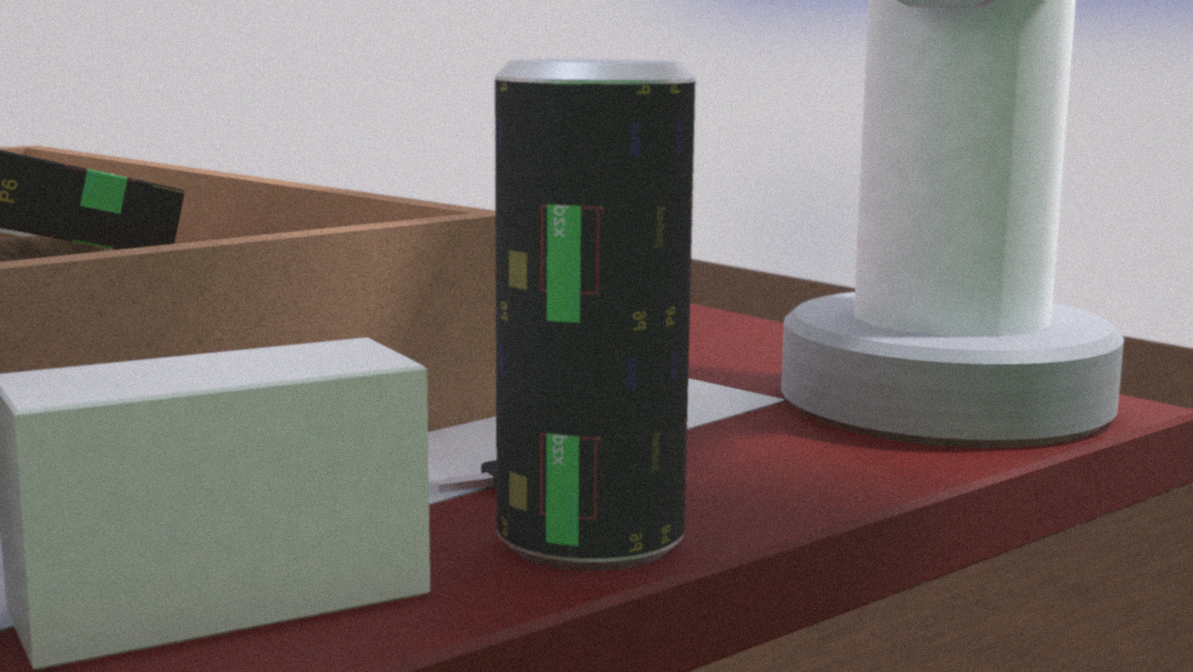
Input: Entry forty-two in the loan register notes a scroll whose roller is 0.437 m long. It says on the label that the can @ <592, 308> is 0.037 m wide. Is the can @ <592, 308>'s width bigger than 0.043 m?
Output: no
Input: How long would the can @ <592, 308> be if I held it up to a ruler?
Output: 0.096 m end to end.
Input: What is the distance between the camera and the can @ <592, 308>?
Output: 0.268 m.
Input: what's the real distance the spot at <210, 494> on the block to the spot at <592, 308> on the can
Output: I get 0.075 m.
